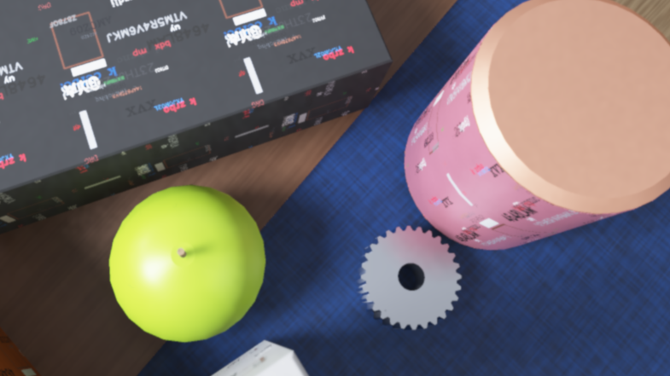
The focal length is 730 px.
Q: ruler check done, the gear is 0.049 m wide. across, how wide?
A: 0.049 m
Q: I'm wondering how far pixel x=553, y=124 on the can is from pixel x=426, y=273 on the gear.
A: 0.116 m
